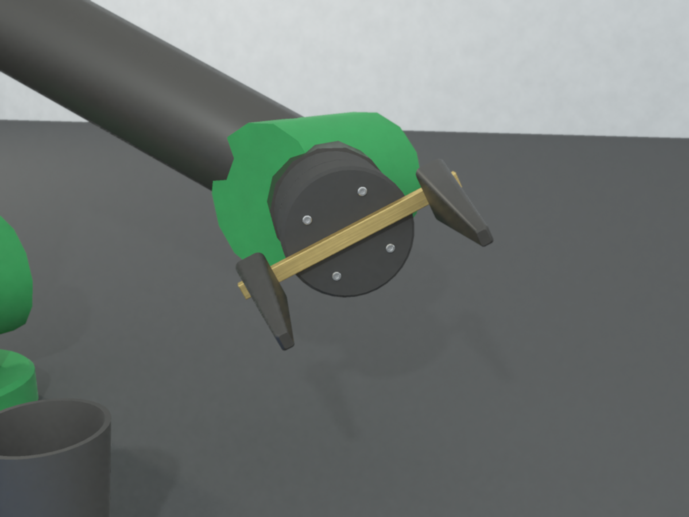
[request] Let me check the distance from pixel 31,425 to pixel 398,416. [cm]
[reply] 30.9
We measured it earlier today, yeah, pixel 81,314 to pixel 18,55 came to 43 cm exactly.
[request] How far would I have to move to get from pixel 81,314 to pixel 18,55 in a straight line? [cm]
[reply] 43
